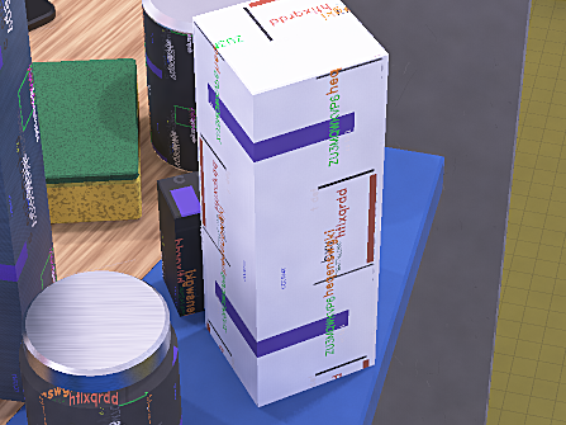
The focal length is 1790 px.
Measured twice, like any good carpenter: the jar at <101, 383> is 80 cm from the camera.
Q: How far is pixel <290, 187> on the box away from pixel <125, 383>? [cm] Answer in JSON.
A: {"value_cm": 11.9}
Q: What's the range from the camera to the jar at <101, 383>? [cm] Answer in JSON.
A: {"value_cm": 80}
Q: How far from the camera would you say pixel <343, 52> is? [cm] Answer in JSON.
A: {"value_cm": 81}
